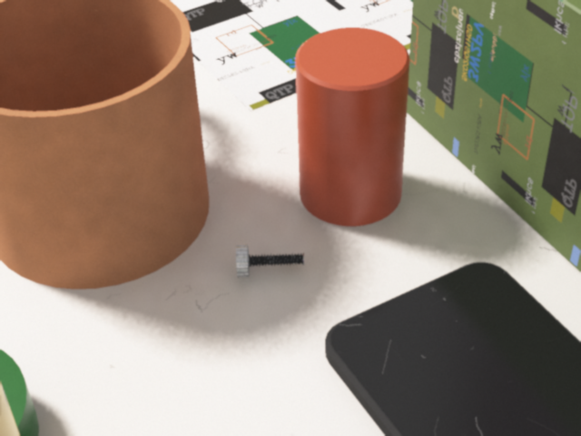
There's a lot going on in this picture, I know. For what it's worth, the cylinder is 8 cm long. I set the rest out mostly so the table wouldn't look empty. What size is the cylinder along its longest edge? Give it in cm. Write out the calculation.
Actual span ~ 8.0 cm (from the question)
Answer: 8.0 cm
